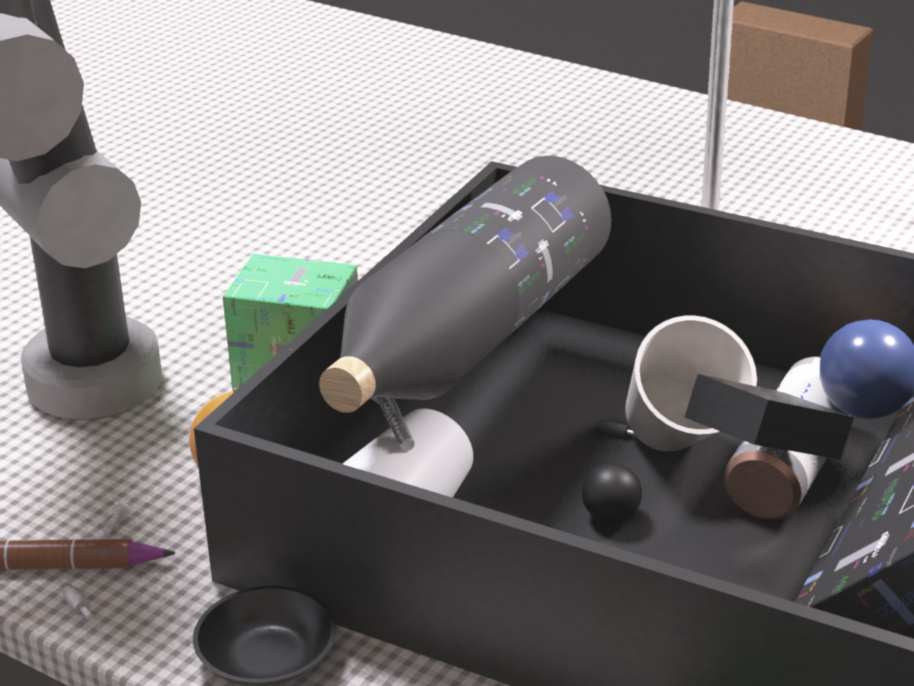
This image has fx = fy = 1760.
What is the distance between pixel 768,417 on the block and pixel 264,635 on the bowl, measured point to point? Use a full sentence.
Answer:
A string stretched from pixel 768,417 on the block to pixel 264,635 on the bowl would measure 0.334 m.
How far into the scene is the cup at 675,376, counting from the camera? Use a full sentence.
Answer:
The scene depth at the cup at 675,376 is 1.25 m.
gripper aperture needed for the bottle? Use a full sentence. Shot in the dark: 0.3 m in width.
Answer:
In reality, the bottle is 0.086 m wide.
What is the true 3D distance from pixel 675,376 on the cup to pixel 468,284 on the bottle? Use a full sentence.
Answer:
Measured in 3D, the distance from pixel 675,376 on the cup to pixel 468,284 on the bottle is 0.206 m.
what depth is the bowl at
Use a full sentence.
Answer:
The camera is separated from the bowl by 1.081 m.
